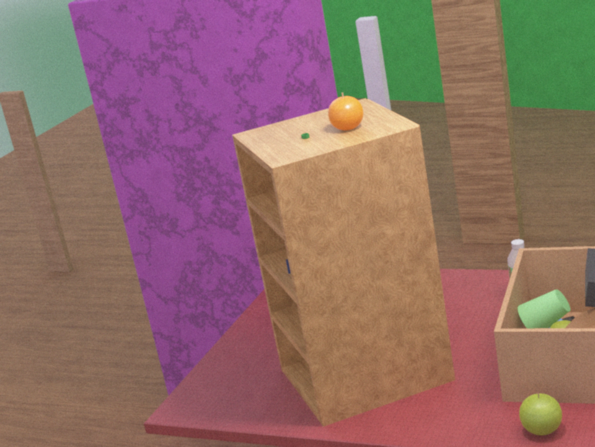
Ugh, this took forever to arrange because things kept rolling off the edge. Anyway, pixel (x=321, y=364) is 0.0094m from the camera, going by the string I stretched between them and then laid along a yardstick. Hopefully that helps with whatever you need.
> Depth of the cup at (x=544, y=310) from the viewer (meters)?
2.38m
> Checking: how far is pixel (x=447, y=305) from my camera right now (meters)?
2.72m
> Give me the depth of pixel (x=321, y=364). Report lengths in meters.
That 0.0094m doesn't fit this picture. I'd estimate 2.26m.
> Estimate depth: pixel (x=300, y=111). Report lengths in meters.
3.09m
